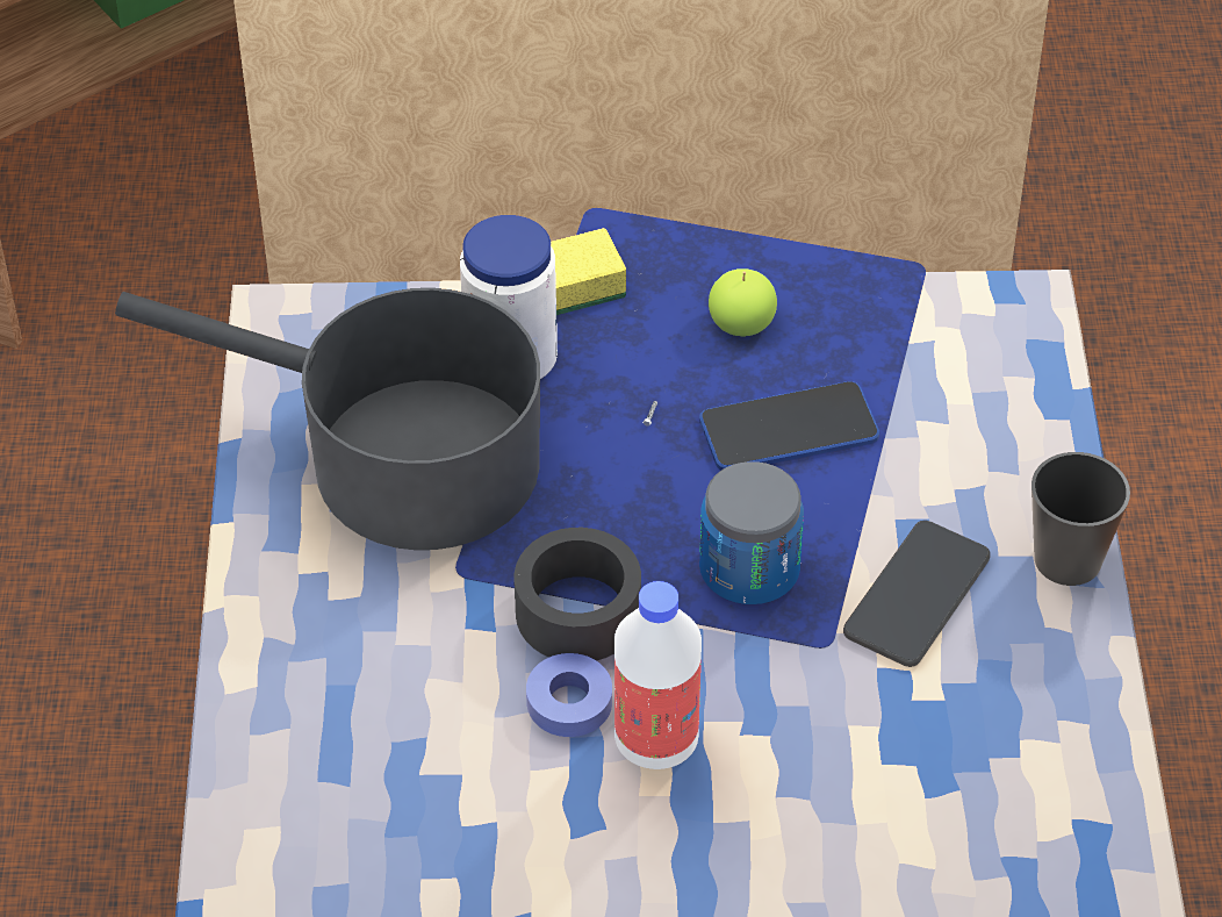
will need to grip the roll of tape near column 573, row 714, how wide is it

Around 0.07 meters across.

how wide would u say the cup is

Close to 0.07 meters.

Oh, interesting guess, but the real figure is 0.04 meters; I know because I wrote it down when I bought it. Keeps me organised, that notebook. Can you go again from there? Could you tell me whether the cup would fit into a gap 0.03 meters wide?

nope

